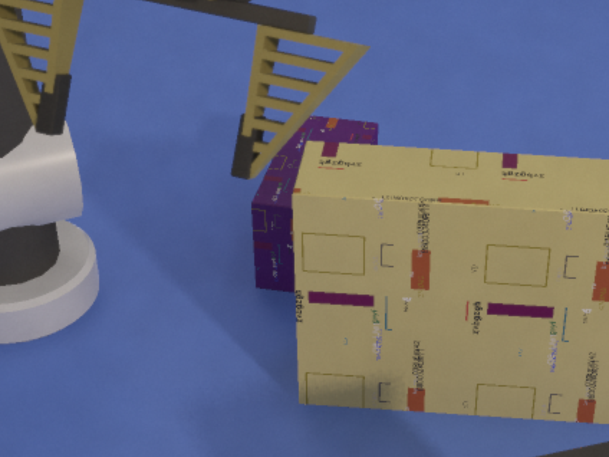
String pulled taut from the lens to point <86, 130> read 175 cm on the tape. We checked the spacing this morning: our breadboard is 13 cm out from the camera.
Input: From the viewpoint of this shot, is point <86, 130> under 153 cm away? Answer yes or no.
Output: No.
